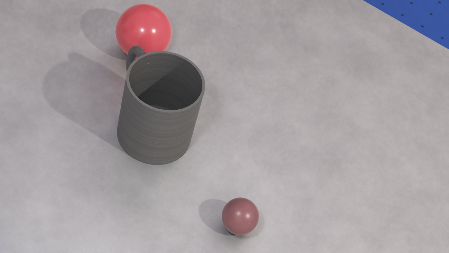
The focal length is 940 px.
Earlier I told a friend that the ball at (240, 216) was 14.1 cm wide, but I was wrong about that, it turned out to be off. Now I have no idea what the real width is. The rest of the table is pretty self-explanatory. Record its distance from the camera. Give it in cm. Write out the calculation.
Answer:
Real size ≈ 3.9 cm
Edges: (221, 216), (258, 216)
Size in the image = 258 - 221 = 37 px
Distance = focal length · real size / size in the image = 940 · 3.9 / 37 = 99.1 cm
